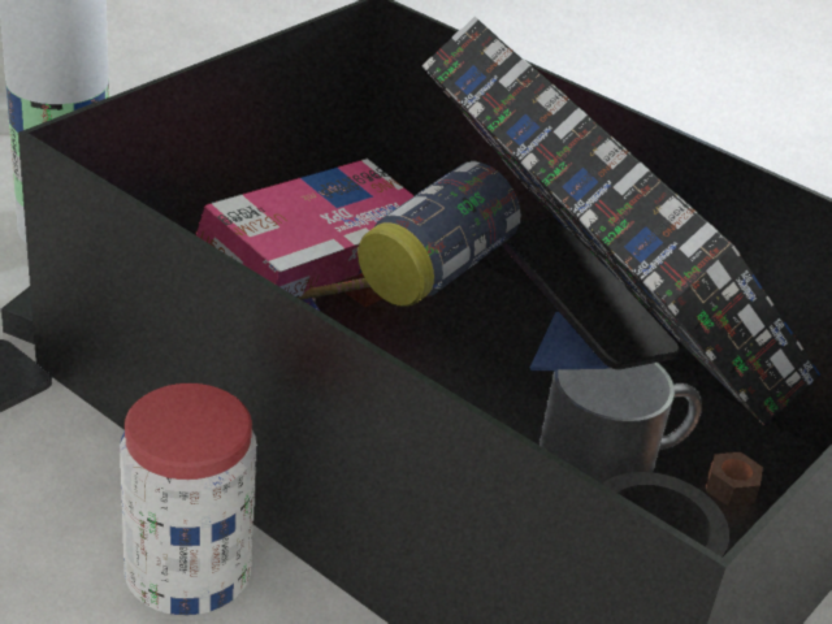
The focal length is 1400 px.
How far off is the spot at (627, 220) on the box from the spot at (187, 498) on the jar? about 326 millimeters
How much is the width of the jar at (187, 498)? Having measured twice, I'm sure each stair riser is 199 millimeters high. about 84 millimeters
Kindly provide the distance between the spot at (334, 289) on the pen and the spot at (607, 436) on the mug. about 255 millimeters
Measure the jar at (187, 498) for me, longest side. about 158 millimeters
